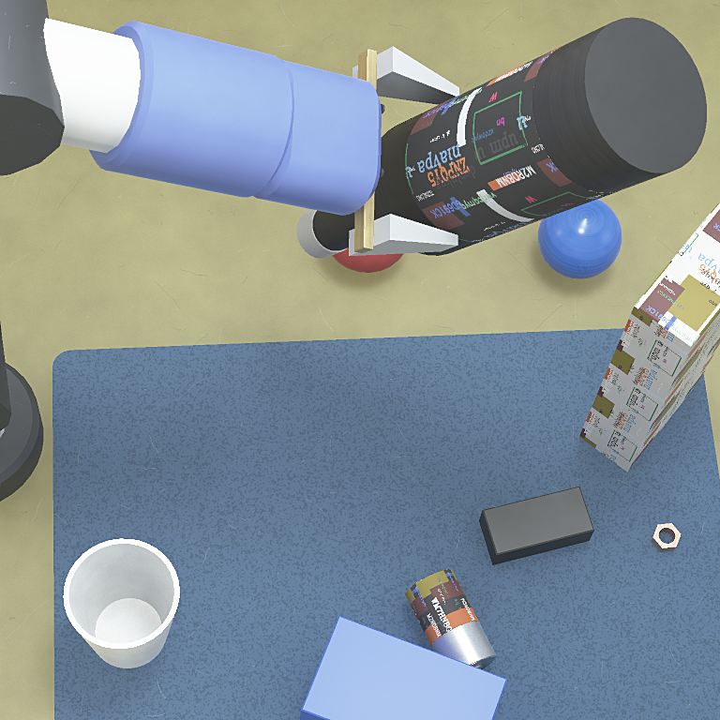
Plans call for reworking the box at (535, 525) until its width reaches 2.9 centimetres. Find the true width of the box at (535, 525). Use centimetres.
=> Probably around 3.4 centimetres.
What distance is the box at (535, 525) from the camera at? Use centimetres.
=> The box at (535, 525) sits about 122.4 centimetres away.
